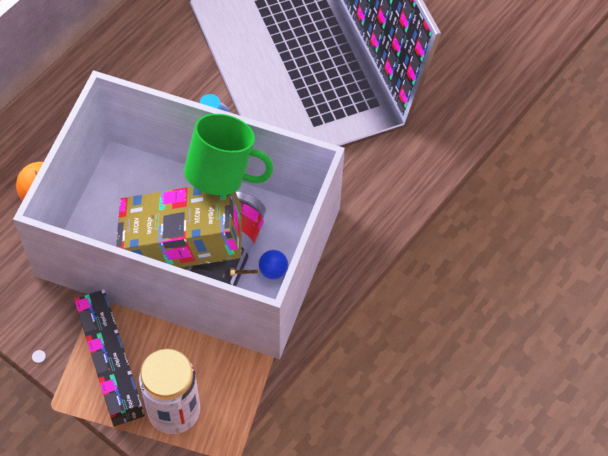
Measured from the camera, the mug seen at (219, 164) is 1.72 meters away.
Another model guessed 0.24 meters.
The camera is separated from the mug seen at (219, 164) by 1.72 meters.
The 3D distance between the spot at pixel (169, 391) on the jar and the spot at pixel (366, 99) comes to 0.62 meters.
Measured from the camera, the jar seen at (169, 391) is 1.62 meters away.
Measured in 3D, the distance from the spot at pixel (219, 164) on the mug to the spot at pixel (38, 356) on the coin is 0.38 meters.
